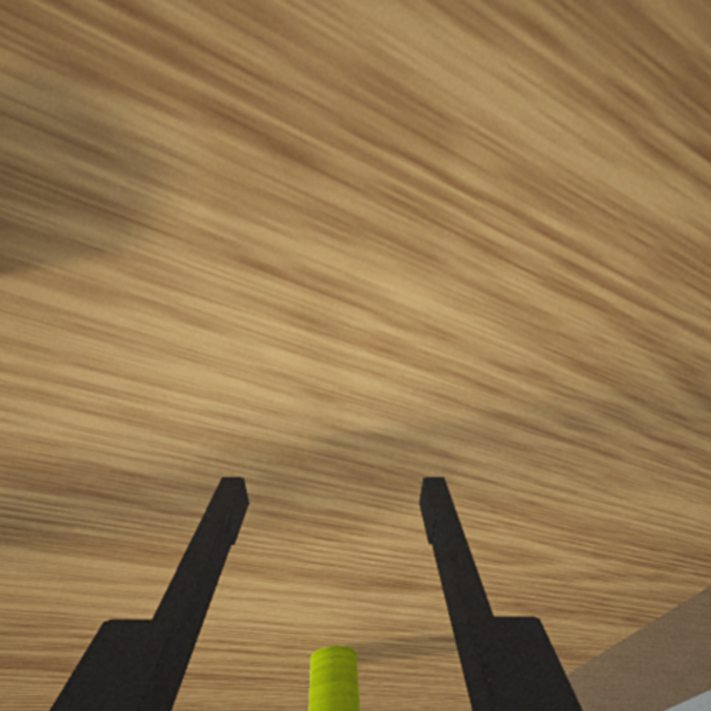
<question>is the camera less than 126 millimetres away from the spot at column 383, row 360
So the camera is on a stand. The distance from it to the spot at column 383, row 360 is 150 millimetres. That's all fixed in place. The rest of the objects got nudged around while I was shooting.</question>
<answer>no</answer>
